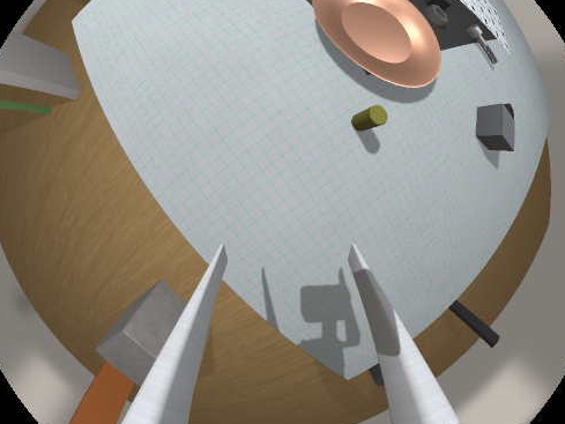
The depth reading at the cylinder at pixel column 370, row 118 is 0.141 m.
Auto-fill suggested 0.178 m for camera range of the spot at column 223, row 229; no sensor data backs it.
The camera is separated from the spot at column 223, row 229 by 0.19 m.
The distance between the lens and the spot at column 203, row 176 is 0.177 m.
